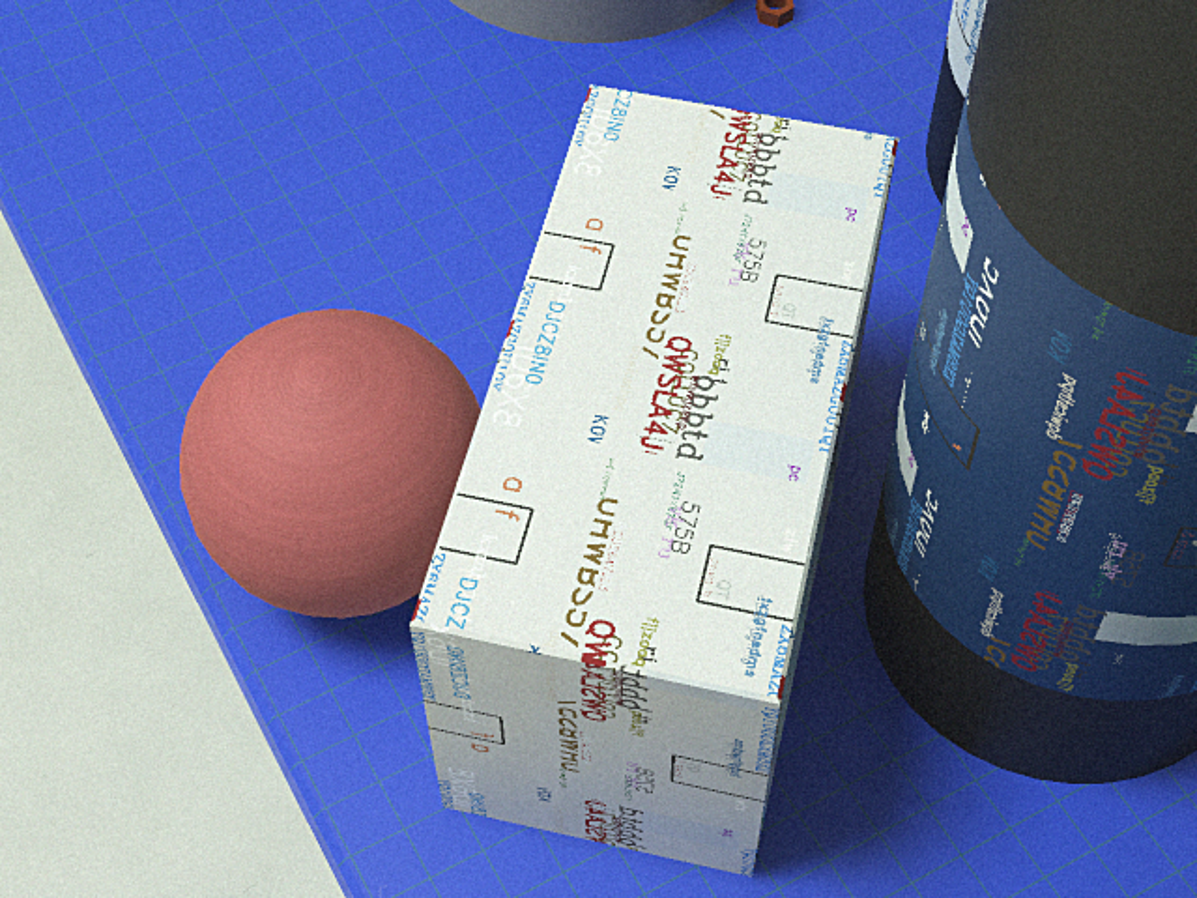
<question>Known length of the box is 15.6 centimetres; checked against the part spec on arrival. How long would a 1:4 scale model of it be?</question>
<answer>3.9 centimetres</answer>
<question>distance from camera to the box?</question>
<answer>36 centimetres</answer>
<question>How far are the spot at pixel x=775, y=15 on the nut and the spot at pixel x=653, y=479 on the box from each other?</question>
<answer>21.9 centimetres</answer>
